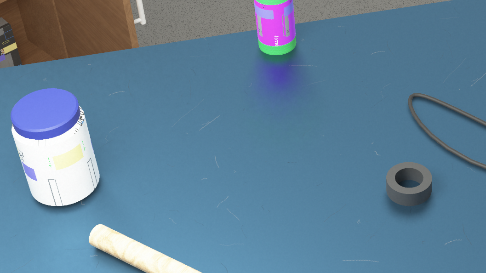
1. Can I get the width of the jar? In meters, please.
0.078
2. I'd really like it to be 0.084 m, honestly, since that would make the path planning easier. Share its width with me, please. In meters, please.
0.078
